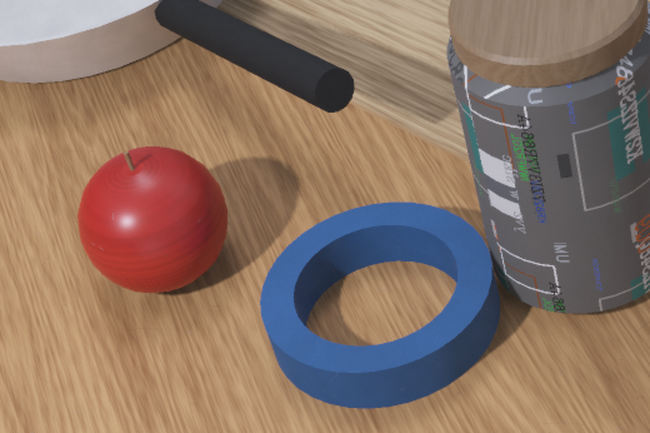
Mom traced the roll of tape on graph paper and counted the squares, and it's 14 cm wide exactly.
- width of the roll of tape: 14 cm.
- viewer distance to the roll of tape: 98.9 cm.
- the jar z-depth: 92.6 cm.
